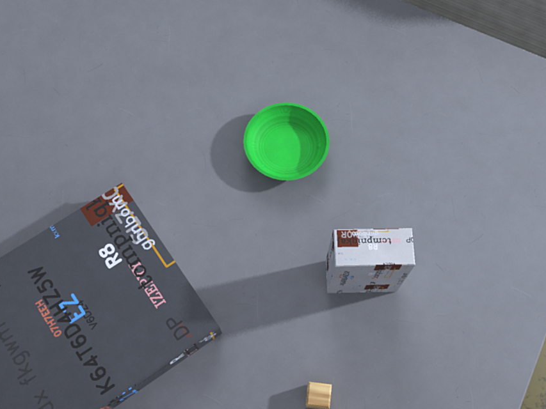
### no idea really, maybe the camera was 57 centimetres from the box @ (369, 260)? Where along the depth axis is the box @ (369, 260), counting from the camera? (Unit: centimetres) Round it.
58 centimetres from the camera.

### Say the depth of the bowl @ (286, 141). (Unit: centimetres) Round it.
The bowl @ (286, 141) sits about 72 centimetres away.

